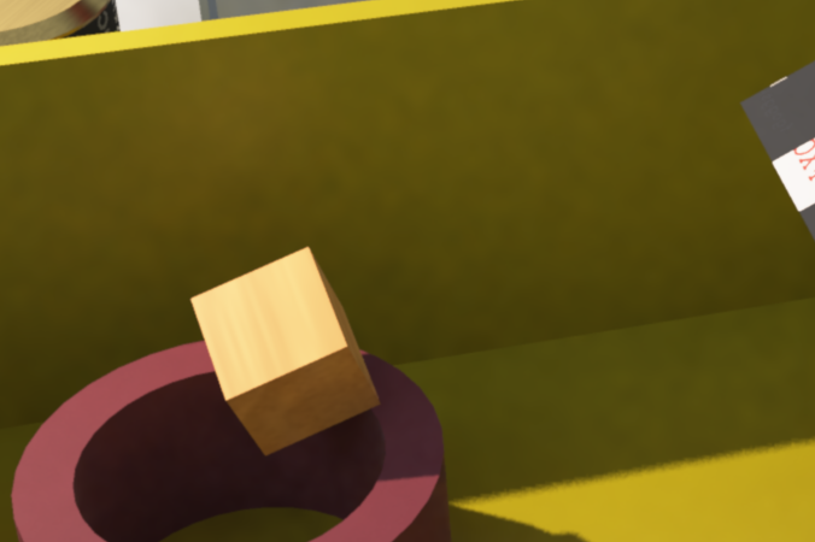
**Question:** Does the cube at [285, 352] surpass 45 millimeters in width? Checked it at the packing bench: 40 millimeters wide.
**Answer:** No.

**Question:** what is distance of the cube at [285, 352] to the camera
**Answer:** Depth: 620 millimeters.

